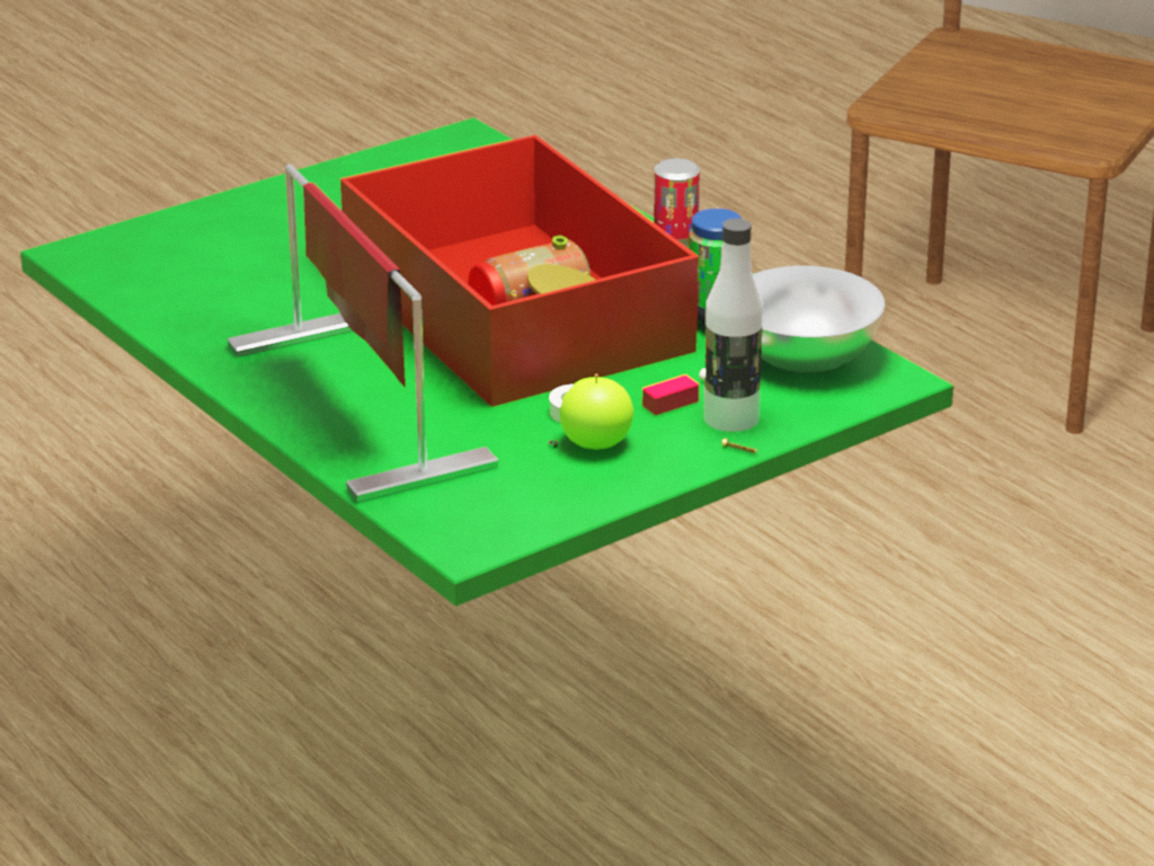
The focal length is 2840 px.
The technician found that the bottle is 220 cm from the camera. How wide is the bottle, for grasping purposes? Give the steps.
Distance = 220.0 cm, as given
Opposite edges: (705, 324), (762, 325)
Apparent size = sqrt((762 - 705)**2 + (325 - 324)**2) = 57 px
Actual size = distance * apparent size / focal length = 220.0 * 57 / 2840 = 4.4 cm
